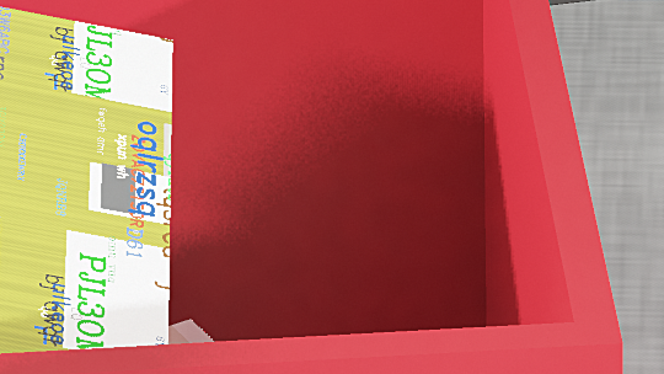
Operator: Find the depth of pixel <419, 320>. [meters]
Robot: 1.56 m.
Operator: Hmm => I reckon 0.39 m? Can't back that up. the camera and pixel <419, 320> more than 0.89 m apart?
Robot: Yes.
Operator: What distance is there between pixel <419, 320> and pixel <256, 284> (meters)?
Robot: 0.06 m.
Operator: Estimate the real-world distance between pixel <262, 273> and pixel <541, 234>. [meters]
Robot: 0.24 m.
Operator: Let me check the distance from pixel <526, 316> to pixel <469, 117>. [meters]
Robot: 0.14 m.
